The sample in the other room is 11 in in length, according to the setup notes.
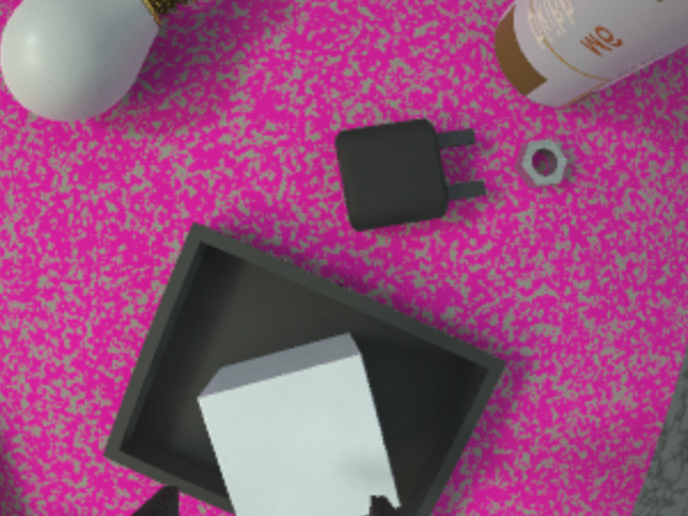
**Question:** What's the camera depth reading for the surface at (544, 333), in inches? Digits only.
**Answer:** 10.1

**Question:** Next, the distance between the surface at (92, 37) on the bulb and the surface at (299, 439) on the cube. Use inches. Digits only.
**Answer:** 6.3

